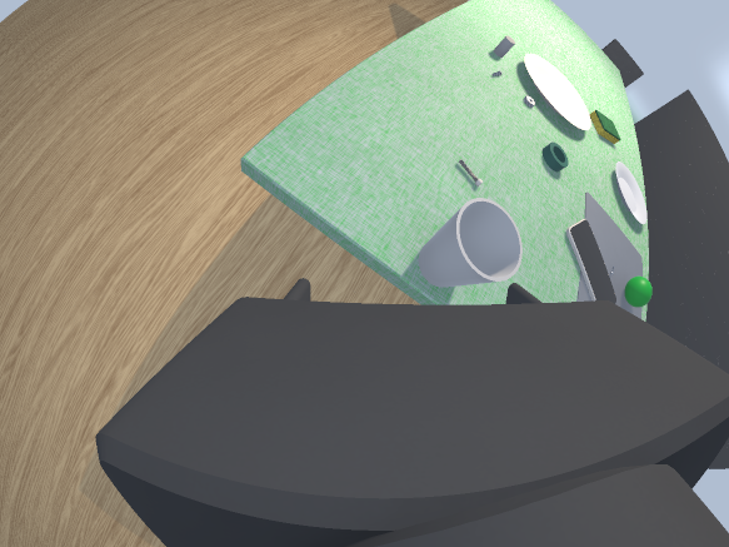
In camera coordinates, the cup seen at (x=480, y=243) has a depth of 28 cm.
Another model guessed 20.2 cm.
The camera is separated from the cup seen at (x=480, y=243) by 28 cm.
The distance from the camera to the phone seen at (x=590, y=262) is 38.5 cm.
